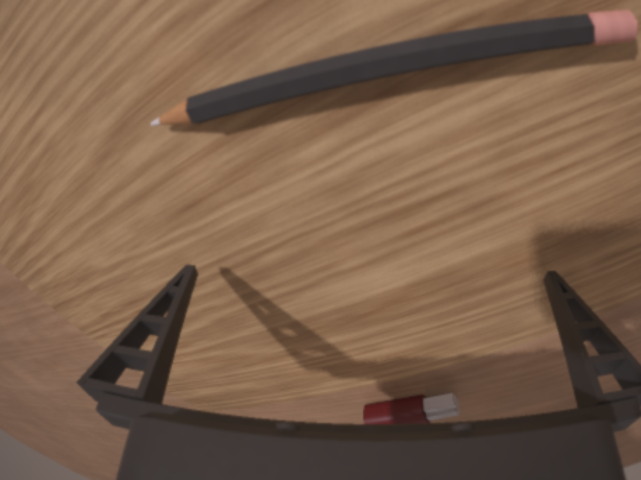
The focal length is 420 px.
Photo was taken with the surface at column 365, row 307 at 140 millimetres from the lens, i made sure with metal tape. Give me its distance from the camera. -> 140 millimetres
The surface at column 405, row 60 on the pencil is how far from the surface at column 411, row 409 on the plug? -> About 158 millimetres
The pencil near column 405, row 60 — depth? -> About 74 millimetres
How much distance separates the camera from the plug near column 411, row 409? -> About 180 millimetres
